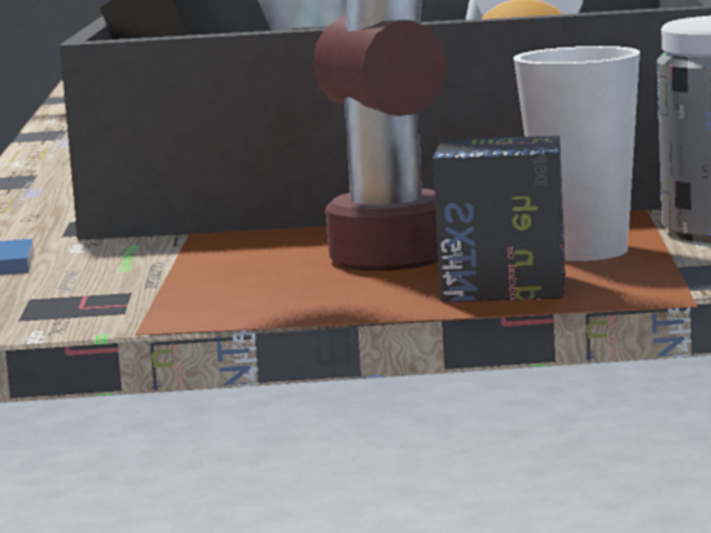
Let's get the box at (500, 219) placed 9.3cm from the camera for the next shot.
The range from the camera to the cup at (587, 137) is 114.2cm.
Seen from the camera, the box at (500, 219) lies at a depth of 107.5cm.
